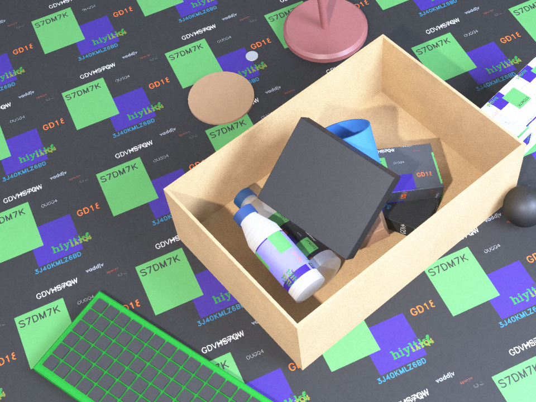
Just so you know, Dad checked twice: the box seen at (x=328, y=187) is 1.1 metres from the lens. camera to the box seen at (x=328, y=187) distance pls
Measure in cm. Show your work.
Depth = 110.0 cm (given)
So the depth is 110.0 cm.
